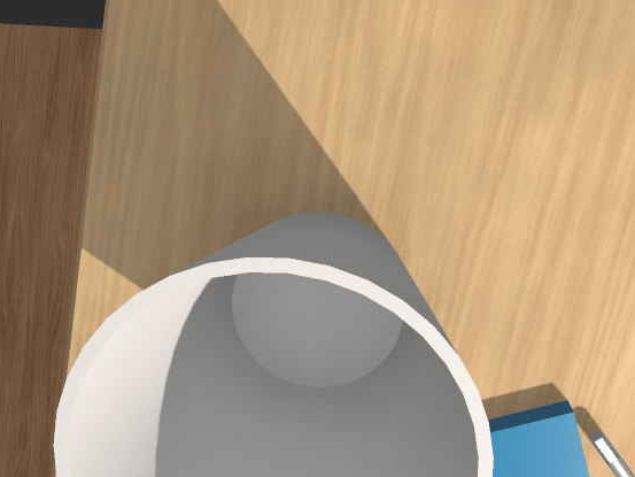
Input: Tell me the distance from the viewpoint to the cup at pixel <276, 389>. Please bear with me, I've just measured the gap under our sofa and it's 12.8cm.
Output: 24.9cm, roughly.
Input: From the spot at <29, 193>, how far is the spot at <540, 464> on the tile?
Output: Just about 92cm.
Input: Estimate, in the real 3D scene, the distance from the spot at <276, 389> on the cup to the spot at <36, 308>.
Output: Estimated: 91cm.
